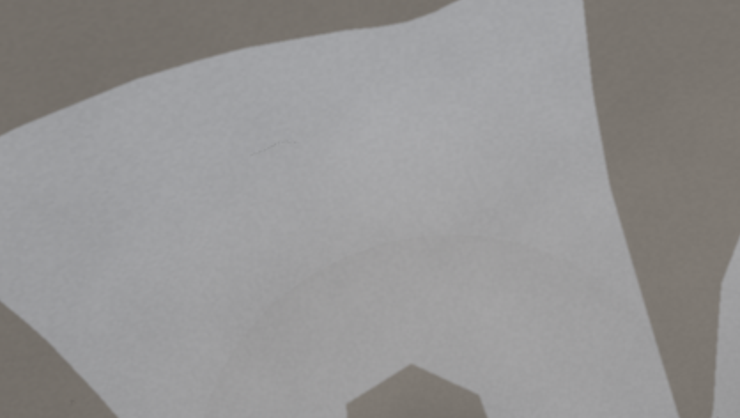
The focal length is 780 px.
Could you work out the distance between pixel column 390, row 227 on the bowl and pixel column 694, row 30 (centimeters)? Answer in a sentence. The Euclidean distance from pixel column 390, row 227 on the bowl to pixel column 694, row 30 measures 4.5 centimeters.
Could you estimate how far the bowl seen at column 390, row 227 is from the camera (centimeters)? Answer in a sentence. Relative to the camera, the bowl seen at column 390, row 227 sits at a depth of 10.7 centimeters.
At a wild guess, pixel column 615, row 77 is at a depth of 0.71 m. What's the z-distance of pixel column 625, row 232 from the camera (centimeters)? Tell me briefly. The camera depth at pixel column 625, row 232 is 10.9 centimeters.
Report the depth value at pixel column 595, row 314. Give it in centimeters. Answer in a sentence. In camera coordinates, pixel column 595, row 314 has a depth of 11.2 centimeters.
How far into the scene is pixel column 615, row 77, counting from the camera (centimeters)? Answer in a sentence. The camera is separated from pixel column 615, row 77 by 9.6 centimeters.
